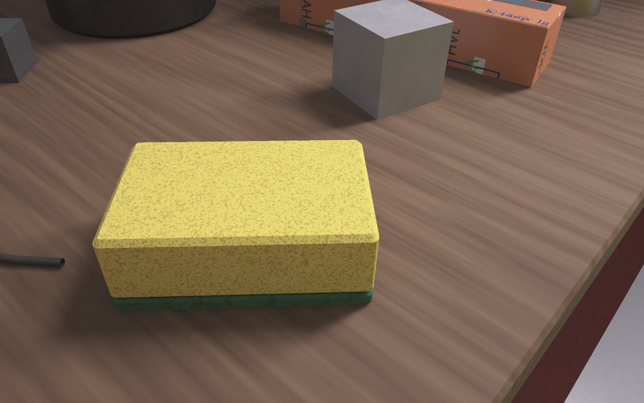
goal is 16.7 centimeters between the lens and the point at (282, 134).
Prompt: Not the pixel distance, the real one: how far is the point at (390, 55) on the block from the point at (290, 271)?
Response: Roughly 14.3 centimeters

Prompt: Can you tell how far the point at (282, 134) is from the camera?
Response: Roughly 27.9 centimeters

